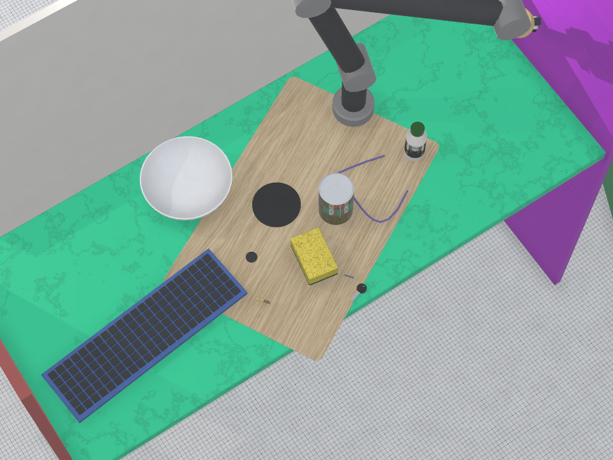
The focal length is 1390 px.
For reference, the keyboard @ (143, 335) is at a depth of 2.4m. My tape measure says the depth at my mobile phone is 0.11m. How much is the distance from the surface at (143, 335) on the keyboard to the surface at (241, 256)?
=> 0.22m.
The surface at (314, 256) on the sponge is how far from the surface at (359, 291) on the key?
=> 0.1m.
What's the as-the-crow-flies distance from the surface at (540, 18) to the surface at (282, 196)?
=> 0.55m.
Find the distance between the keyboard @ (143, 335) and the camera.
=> 2.4m.
